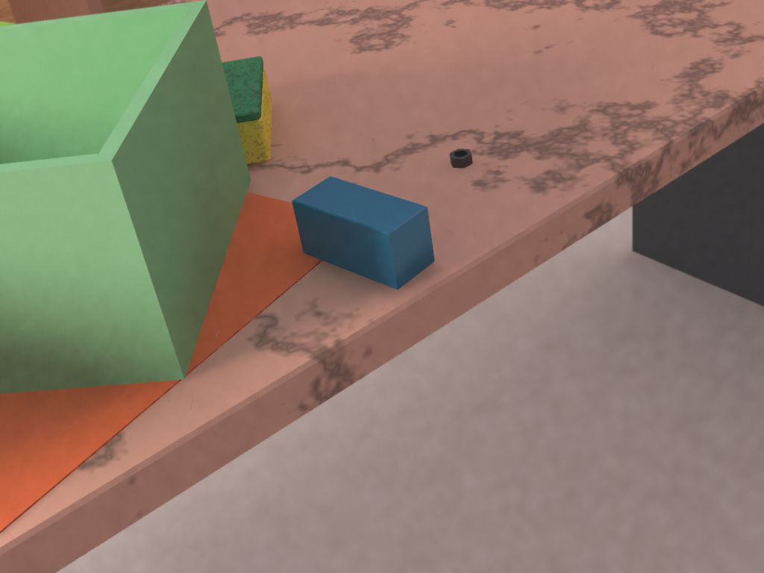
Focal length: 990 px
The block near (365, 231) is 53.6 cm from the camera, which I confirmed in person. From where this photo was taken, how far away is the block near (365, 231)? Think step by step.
Depth ~ 53.6 cm, as given
Answer: 53.6 cm
